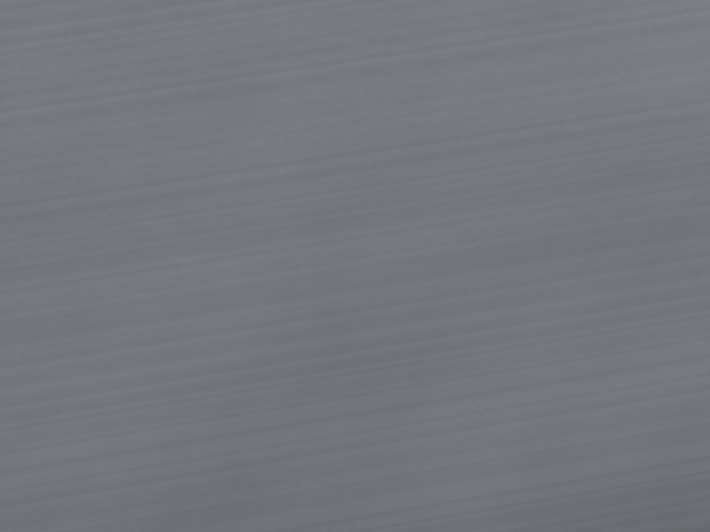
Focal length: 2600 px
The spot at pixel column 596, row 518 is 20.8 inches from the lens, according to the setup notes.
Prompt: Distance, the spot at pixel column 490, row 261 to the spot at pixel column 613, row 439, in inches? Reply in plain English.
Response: The 3D distance between the spot at pixel column 490, row 261 and the spot at pixel column 613, row 439 comes to 2.2 inches.

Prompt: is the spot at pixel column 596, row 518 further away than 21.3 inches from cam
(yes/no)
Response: No

